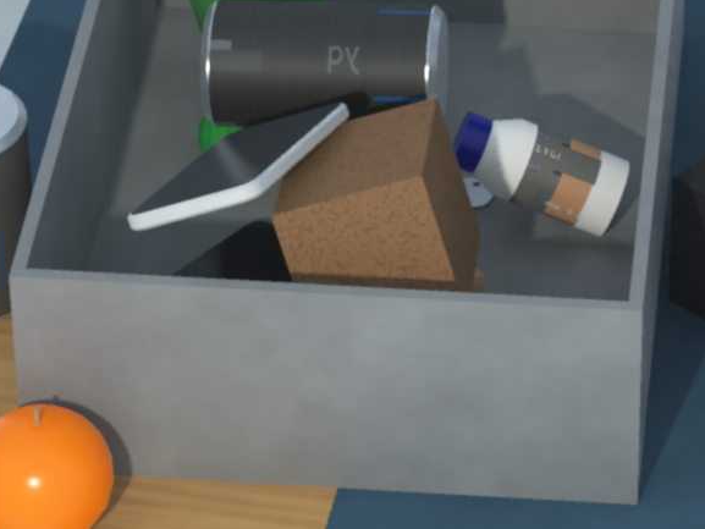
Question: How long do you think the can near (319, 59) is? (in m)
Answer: That's around 0.13 meters.

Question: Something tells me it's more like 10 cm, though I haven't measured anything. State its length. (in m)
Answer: 0.13 meters, roughly.

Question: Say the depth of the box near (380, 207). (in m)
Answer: I'd estimate 2.24 meters.

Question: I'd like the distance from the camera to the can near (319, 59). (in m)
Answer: Approximately 2.4 meters.

